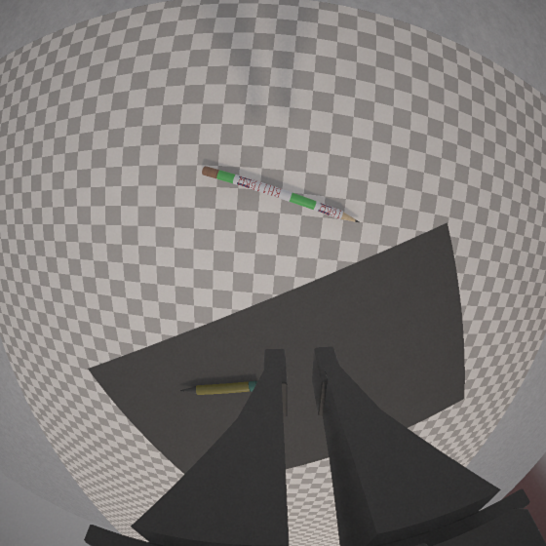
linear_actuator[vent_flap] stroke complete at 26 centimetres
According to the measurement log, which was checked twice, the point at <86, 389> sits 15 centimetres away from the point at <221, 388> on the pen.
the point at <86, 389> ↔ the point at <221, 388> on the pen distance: 15 centimetres.
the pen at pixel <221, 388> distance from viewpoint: 20.3 centimetres.
